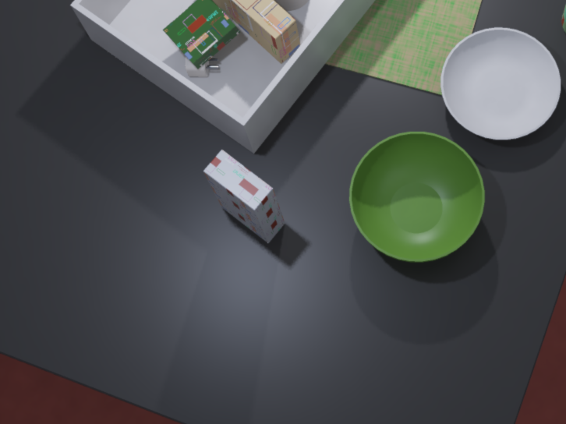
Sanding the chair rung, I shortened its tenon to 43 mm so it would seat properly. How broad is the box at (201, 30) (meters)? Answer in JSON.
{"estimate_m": 0.08}
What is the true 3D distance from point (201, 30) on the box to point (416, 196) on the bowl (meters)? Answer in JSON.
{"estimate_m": 0.38}
